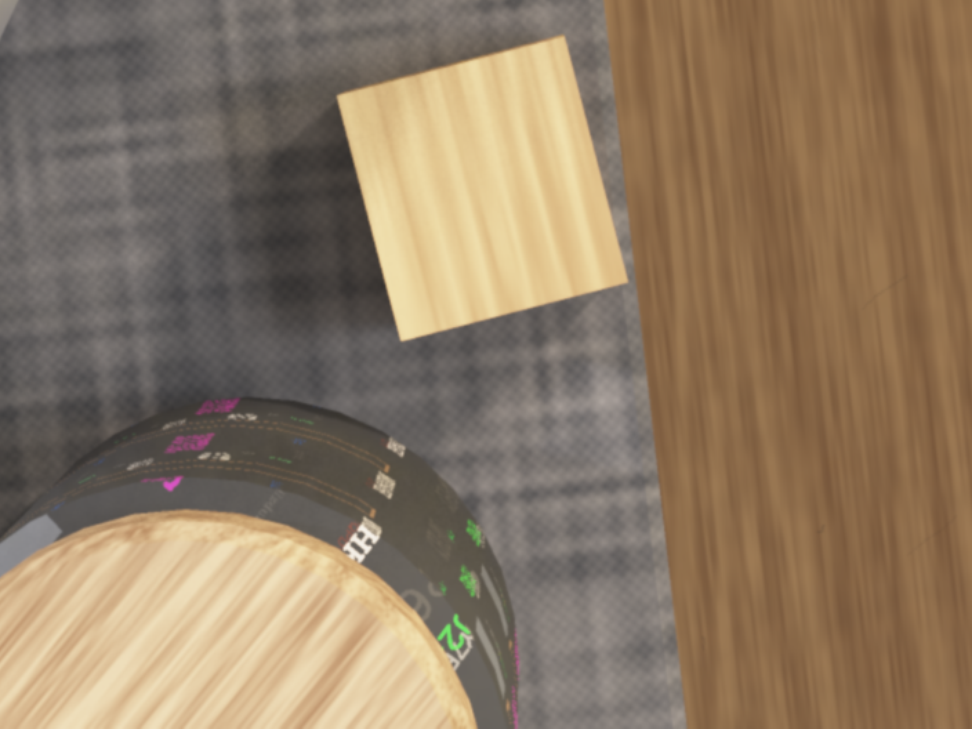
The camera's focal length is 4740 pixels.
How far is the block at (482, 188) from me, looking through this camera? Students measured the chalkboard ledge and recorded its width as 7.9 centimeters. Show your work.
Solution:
Physical size ≈ 3.1 cm
Edges: (368, 217), (595, 158)
Size in pixels = √((595 - 368)² + (217 - 158)²) = 235 px
Depth = focal length · physical size / size in pixels = 4740 · 3.1 / 235 = 62.5 cm
